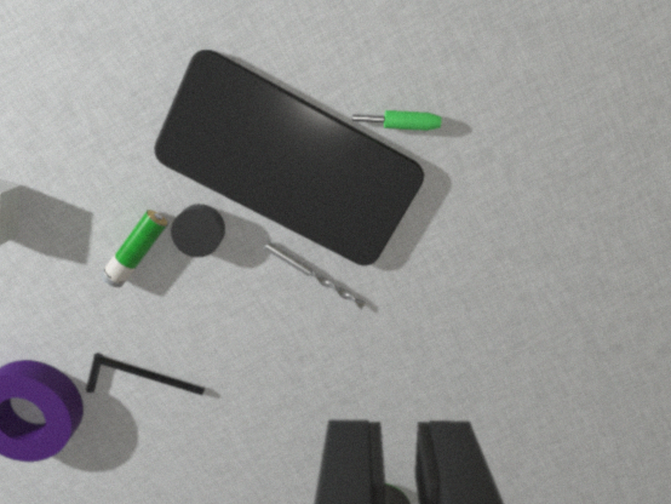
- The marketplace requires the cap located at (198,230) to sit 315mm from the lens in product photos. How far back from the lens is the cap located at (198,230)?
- It's roughly 337mm from the lens.
